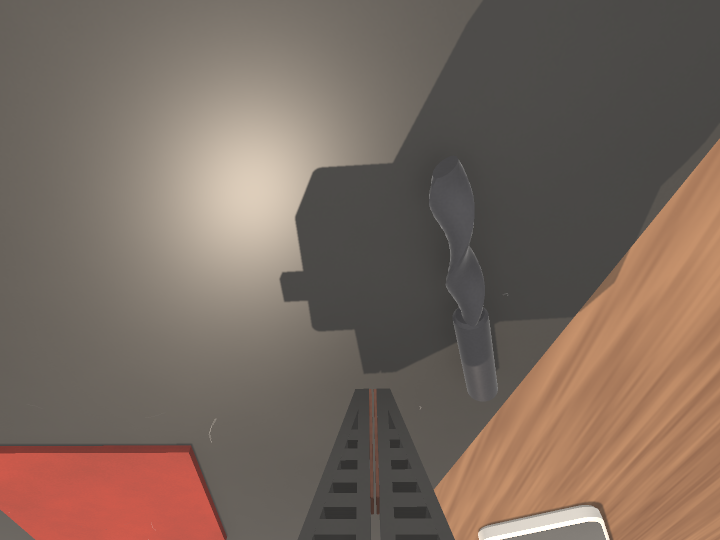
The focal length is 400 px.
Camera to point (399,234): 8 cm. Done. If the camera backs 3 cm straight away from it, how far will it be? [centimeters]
11
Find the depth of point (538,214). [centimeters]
7.8
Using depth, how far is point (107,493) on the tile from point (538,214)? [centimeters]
16.3
